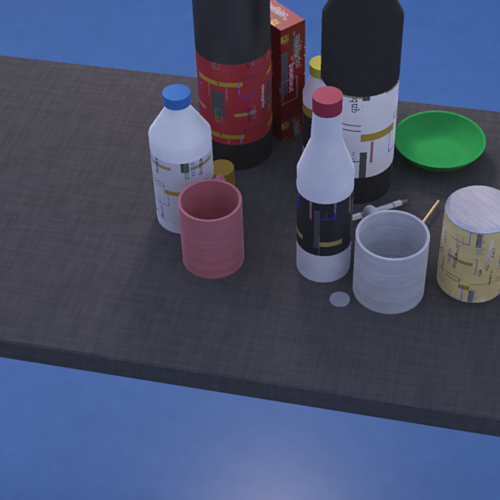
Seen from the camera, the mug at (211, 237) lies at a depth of 1.22 meters.
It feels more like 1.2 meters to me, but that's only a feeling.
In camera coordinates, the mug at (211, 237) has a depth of 1.22 meters.
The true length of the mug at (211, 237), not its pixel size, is 0.11 meters.
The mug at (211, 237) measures 0.07 meters across.
